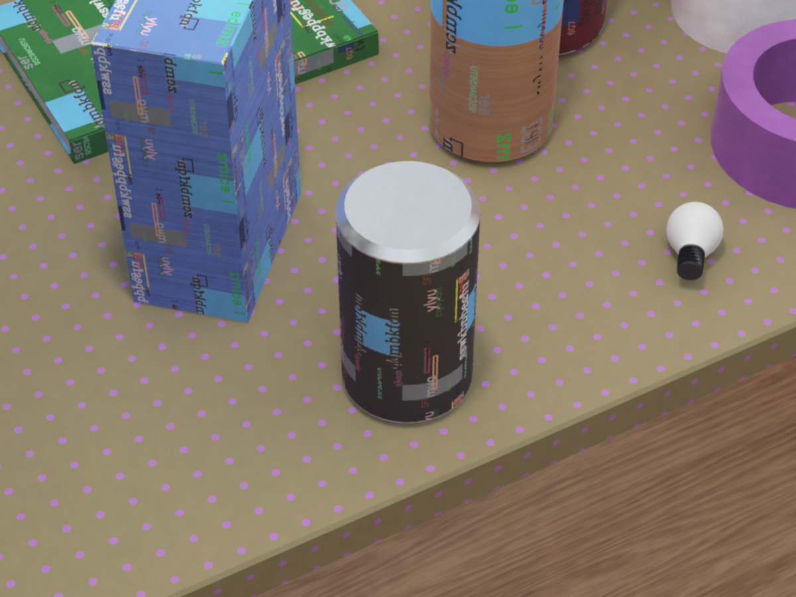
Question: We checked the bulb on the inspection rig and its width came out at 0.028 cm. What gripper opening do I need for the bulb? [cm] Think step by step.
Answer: 0.028 cm can't be right, so I'll go by the picture.
Depth ~ 90.6 cm
Endpoints: (667, 225), (712, 251)
Apparent size = sqrt((712 - 667)**2 + (251 - 225)**2) = 52 px
Focal length ~ 1700 px
Real size = depth * apparent size / focal length = 90.6 * 52 / 1700 = 2.8 cm
